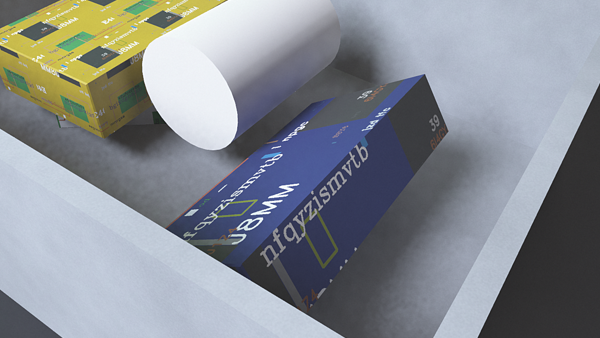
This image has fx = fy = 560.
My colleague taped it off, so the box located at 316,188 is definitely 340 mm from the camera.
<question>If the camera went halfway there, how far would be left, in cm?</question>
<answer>17</answer>
